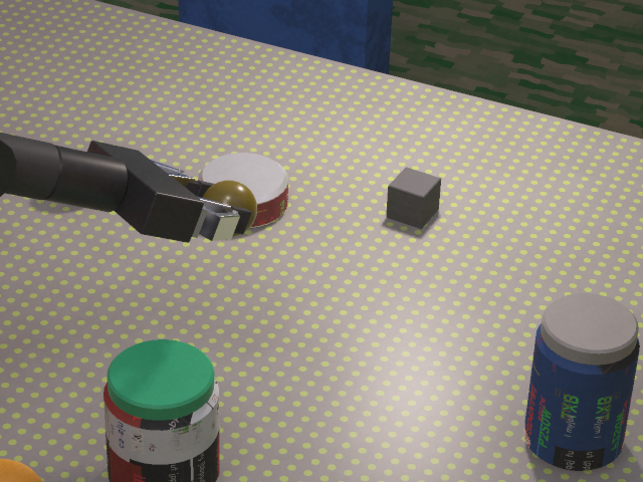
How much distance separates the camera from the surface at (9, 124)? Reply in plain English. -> The surface at (9, 124) sits about 1.83 m away.
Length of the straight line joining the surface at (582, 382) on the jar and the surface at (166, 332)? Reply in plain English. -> That's roughly 0.38 m.
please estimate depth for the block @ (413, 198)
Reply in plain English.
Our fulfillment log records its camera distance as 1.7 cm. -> Roughly 1.69 m. The 1.7 cm figure must have the wrong number or unit.
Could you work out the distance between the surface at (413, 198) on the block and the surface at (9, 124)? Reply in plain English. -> Approximately 0.43 m.
